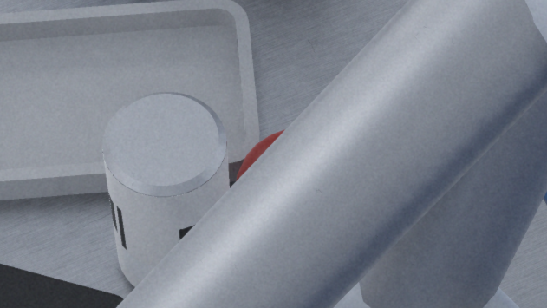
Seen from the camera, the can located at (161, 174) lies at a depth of 1221 mm.
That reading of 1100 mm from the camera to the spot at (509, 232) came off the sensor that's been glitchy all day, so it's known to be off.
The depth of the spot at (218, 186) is 1240 mm.
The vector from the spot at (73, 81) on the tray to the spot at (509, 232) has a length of 395 mm.
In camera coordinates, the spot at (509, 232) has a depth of 1087 mm.
